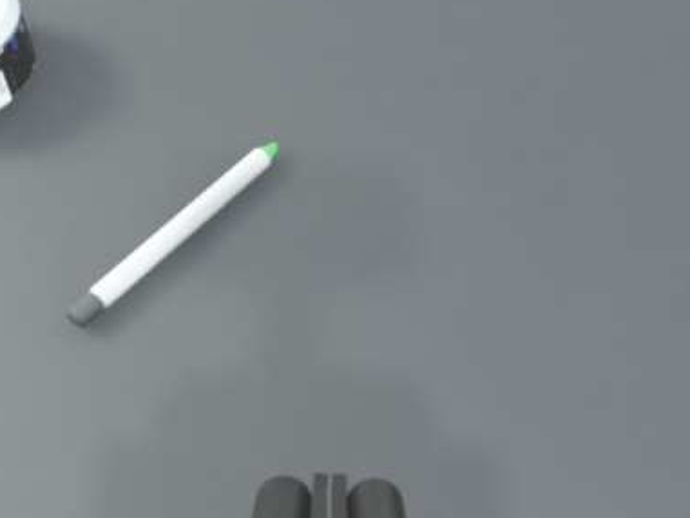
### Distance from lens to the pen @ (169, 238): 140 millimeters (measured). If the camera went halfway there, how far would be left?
70 millimeters

